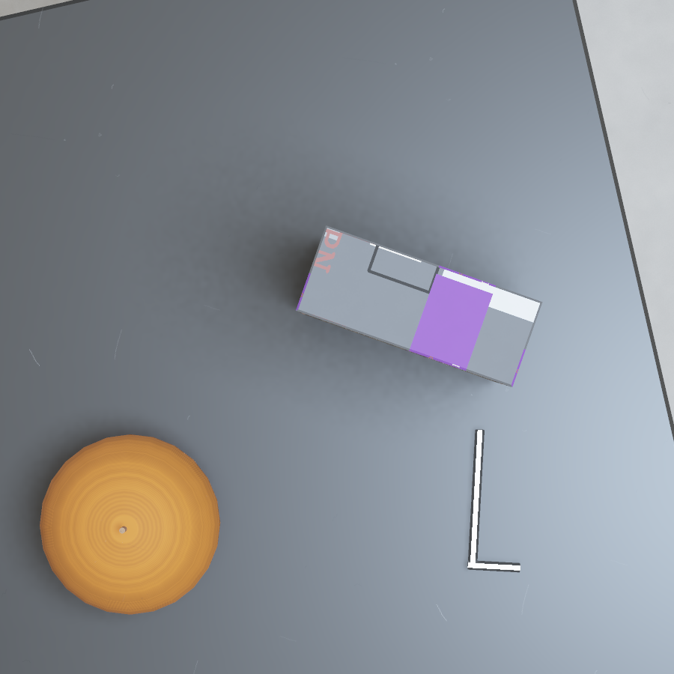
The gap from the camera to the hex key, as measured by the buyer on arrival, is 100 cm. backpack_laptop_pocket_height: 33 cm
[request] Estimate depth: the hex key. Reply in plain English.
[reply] 100 cm from the camera.
